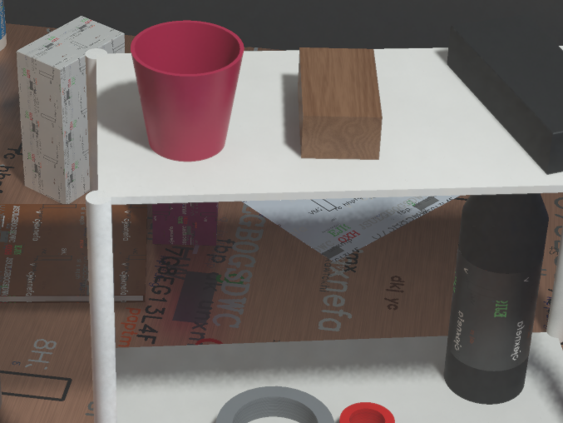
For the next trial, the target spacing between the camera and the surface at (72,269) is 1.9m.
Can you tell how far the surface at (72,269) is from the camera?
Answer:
1.71m
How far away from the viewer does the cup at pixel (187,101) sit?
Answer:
1.26m
